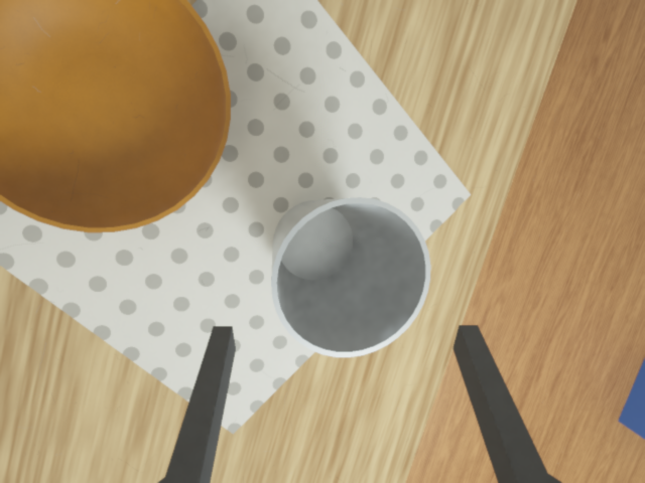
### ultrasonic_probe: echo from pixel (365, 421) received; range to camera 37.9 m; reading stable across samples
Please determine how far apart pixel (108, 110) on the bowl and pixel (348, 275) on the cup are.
roughly 19.5 centimeters

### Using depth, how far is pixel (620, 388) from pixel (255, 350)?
roughly 171.8 centimeters

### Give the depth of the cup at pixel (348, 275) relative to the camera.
roughly 32.5 centimeters

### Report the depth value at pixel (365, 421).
About 37.9 centimeters, going by the photo. Is 37.9 m a typo?

